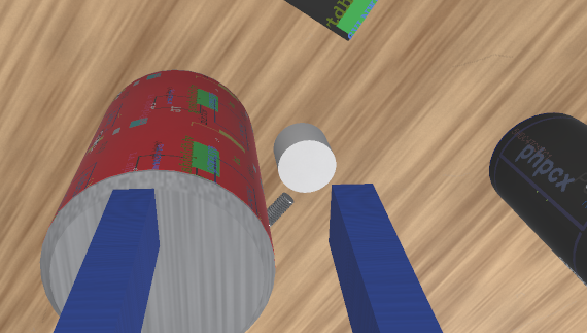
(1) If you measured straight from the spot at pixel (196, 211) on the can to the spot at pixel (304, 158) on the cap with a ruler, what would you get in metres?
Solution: 0.1 meters
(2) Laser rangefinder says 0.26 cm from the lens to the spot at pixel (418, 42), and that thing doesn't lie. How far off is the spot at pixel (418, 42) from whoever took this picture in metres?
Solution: That 0.26 cm doesn't fit this picture. I'd estimate 0.26 meters.
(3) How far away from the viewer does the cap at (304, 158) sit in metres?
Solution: 0.25 meters
